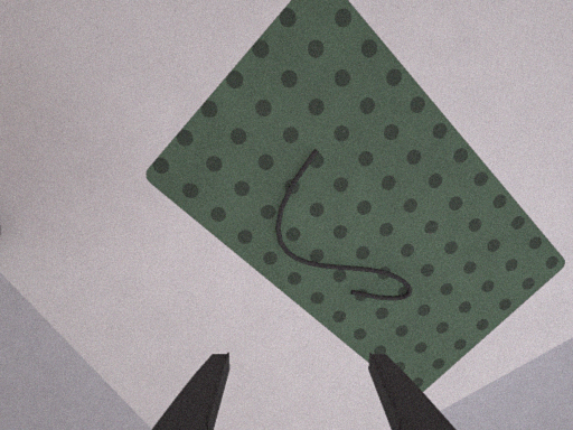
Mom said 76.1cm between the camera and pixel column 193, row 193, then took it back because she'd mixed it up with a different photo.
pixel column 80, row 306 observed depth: 37.4cm
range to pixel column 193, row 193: 35.2cm
